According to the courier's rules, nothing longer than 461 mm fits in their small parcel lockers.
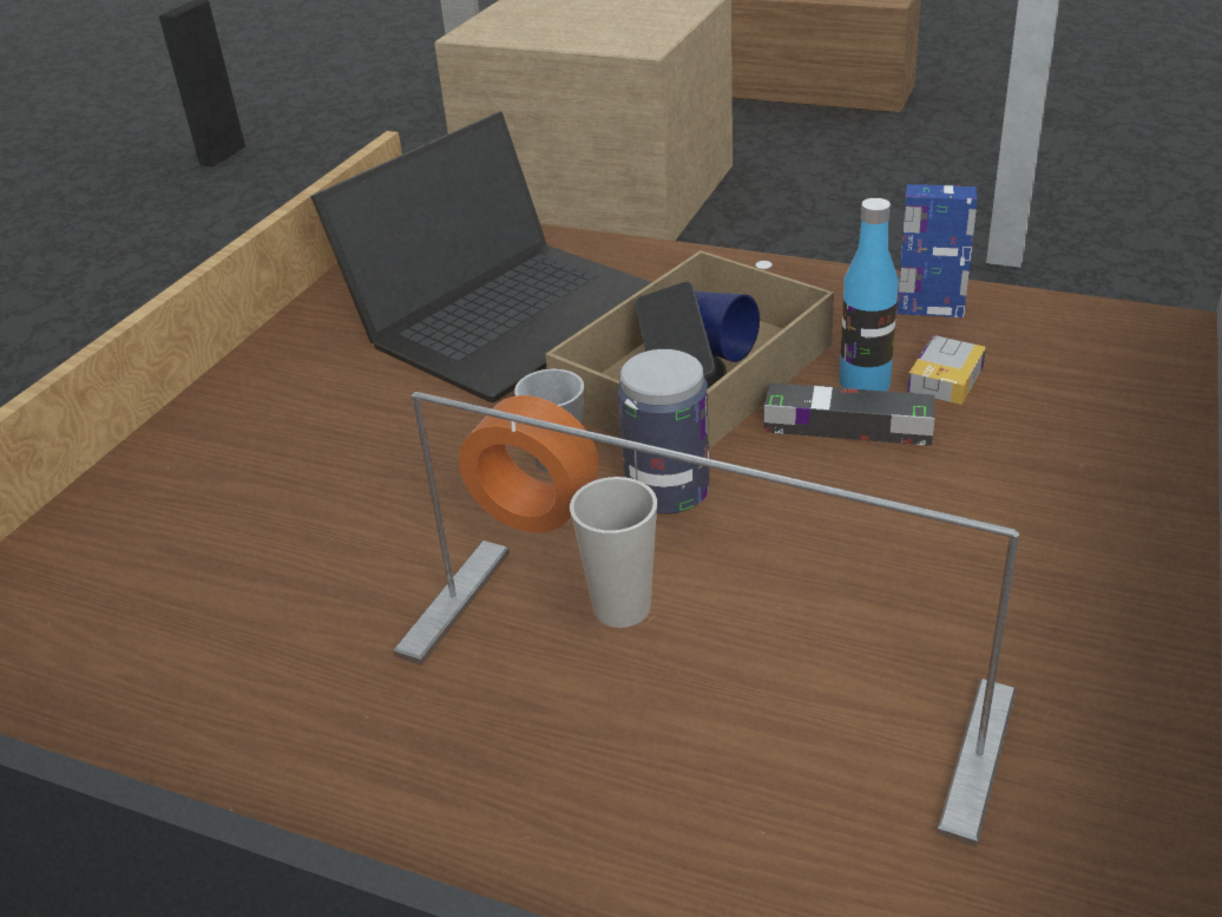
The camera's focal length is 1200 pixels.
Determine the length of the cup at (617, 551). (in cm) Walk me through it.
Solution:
Distance from the camera ≈ 96.6 cm
Opposite edges: (613, 477), (613, 626)
Size in pixels = 626 - 477 = 149 px
Actual size = distance from the camera × size in pixels / focal length = 96.6 × 149 / 1200 = 12.0 cm
